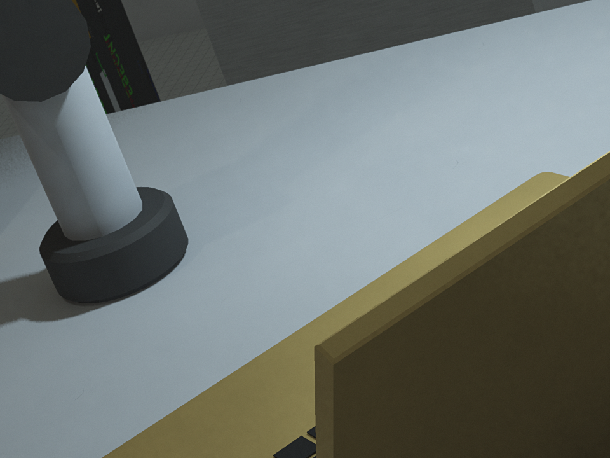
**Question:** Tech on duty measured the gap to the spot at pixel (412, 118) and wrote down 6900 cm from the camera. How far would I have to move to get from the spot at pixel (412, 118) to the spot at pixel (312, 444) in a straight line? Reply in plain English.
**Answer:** I'd say 36.9 cm.

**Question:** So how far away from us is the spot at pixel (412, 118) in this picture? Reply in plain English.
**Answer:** That 6900 cm doesn't fit this picture. I'd estimate 97 cm.

